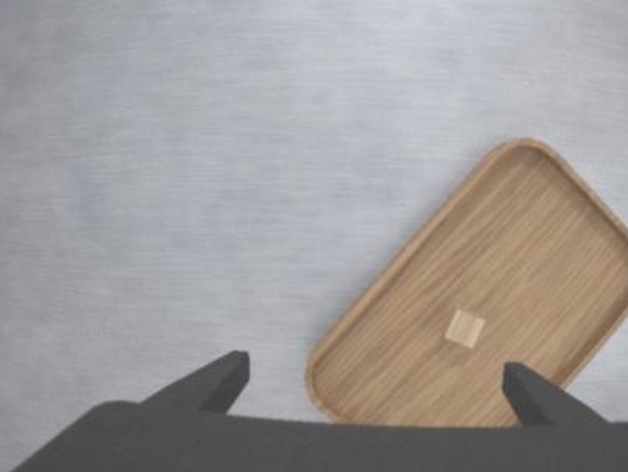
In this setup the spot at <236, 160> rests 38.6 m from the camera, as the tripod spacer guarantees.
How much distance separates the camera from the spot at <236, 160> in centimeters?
About 38.6cm, going by the photo. Is 38.6 m a typo?
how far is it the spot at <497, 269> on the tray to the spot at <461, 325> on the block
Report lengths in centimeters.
My estimate is 5.7cm.
